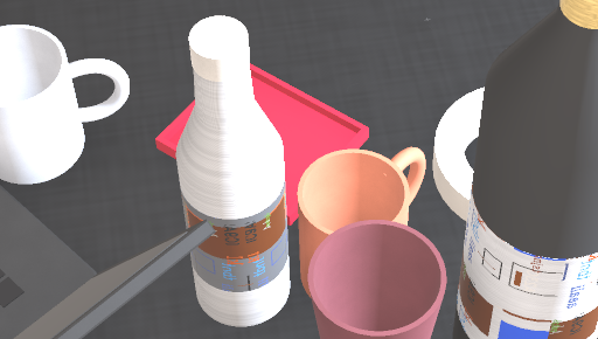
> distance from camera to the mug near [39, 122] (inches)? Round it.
approximately 35 inches
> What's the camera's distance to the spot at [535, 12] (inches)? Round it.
approximately 40 inches
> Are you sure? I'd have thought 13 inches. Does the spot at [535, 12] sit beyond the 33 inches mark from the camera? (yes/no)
yes
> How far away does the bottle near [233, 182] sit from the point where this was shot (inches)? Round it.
approximately 30 inches
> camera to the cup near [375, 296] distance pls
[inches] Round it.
approximately 32 inches
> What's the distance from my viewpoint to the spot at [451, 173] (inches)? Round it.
approximately 36 inches
